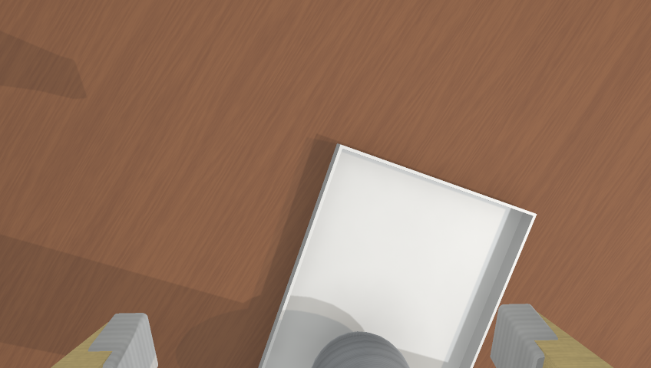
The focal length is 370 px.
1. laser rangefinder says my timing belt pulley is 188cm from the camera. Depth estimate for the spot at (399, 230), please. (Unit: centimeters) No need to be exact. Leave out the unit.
25
